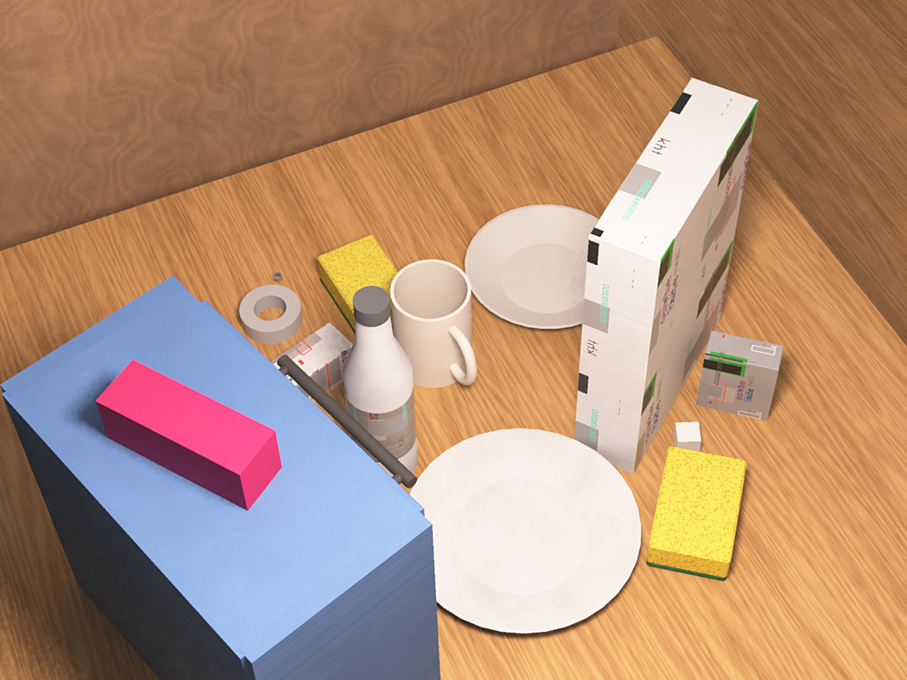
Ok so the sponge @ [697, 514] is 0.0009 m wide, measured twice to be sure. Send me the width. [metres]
Roughly 0.07 m. The 0.0009 m figure must have the wrong number or unit.

